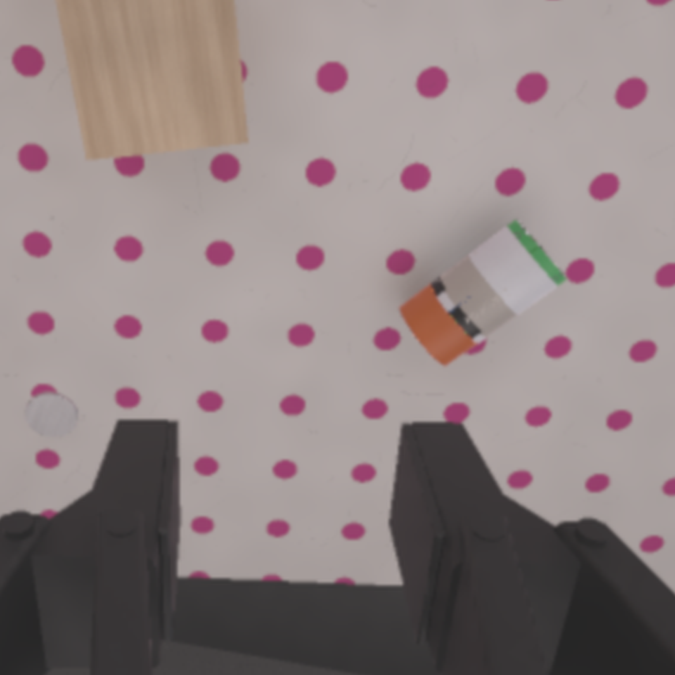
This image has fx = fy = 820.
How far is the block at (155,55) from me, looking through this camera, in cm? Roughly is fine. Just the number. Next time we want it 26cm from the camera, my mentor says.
20
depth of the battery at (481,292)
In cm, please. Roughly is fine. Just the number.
28
